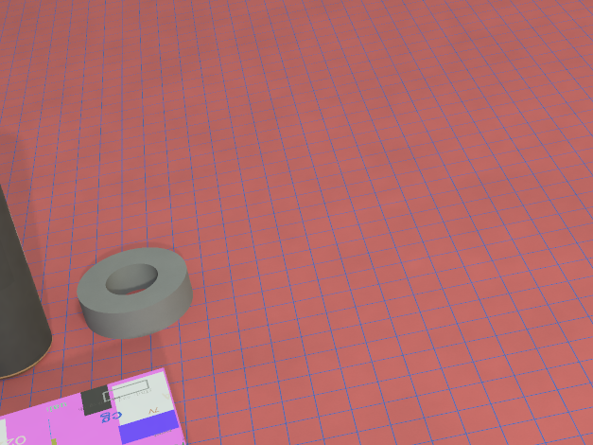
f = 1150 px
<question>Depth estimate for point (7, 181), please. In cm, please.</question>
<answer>86.5 centimetres.</answer>
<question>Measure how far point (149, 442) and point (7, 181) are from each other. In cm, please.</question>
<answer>Just about 41 centimetres.</answer>
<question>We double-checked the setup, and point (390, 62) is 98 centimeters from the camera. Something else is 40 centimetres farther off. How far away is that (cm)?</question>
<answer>It works out to 138 centimetres.</answer>
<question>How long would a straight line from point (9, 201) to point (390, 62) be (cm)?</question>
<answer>33.7 centimetres</answer>
